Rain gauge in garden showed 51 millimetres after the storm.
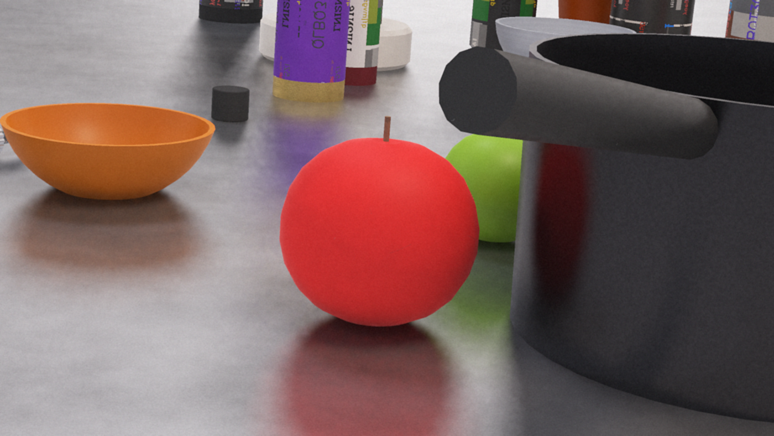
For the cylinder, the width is 25 millimetres.
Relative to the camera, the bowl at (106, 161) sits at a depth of 712 millimetres.
